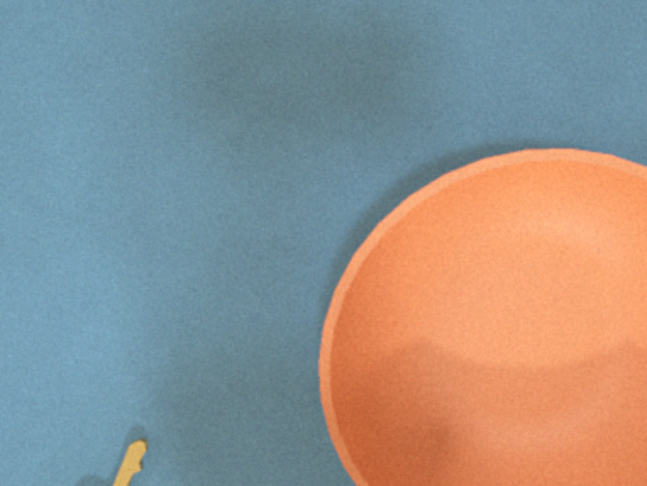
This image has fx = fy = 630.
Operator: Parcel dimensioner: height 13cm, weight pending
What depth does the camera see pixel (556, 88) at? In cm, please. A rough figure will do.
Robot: Roughly 19cm.
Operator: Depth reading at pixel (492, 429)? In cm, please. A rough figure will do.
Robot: About 21cm from the camera.
